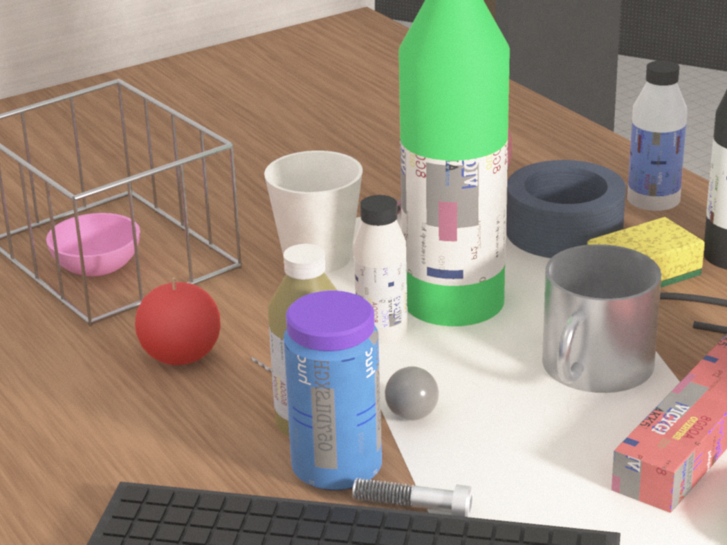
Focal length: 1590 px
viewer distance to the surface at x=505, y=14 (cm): 286.8
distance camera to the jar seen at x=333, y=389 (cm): 110
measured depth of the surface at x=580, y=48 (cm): 298.9
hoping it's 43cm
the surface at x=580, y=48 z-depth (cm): 298.9
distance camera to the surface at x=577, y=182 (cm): 150
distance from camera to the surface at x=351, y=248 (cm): 144.3
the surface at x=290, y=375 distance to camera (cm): 111.4
